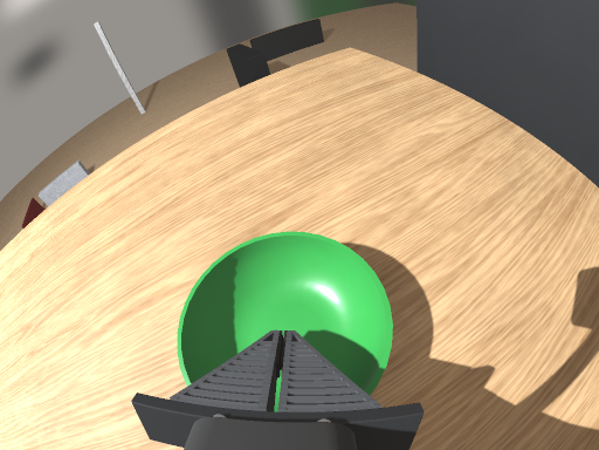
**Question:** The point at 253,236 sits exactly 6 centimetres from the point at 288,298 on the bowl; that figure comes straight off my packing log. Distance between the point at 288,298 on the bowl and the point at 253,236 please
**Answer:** 6 centimetres

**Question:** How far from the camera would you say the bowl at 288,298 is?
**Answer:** 17 centimetres

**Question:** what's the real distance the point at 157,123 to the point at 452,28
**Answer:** 260 centimetres

